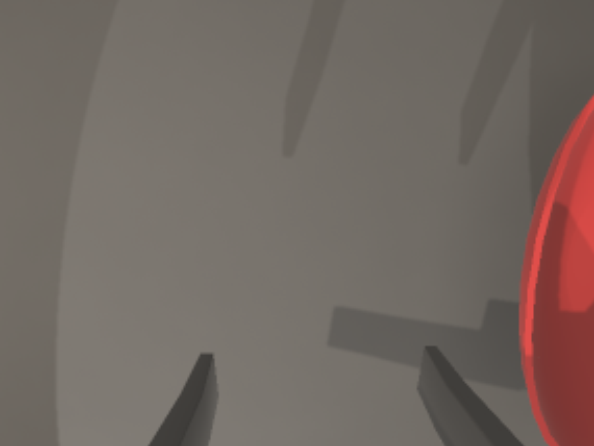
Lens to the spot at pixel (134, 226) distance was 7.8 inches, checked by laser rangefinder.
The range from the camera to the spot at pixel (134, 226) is 7.8 inches.
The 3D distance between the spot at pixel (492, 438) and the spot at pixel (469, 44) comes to 7.5 inches.
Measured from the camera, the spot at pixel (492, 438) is 3.6 inches away.
